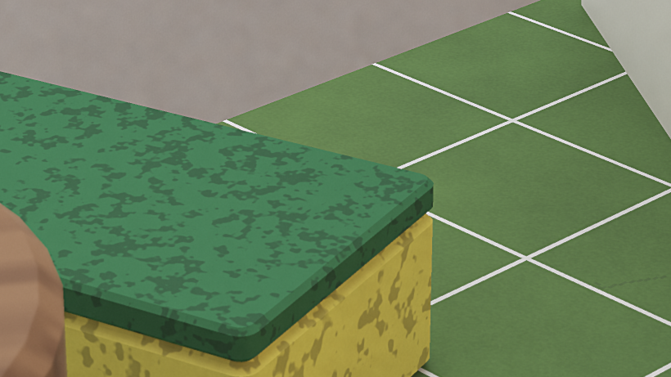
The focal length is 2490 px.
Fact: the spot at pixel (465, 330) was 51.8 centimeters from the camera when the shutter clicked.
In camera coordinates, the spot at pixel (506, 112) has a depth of 61.7 centimeters.
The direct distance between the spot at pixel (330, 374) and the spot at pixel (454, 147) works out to 14.5 centimeters.
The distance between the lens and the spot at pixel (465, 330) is 51.8 centimeters.
